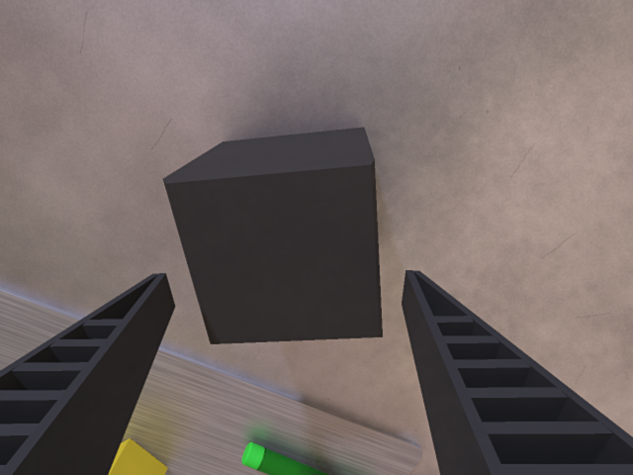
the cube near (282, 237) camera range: 9.8 cm.
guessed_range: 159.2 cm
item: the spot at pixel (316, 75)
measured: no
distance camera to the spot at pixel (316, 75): 13 cm.
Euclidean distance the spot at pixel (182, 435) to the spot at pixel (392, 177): 18.5 cm.
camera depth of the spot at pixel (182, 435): 21.2 cm.
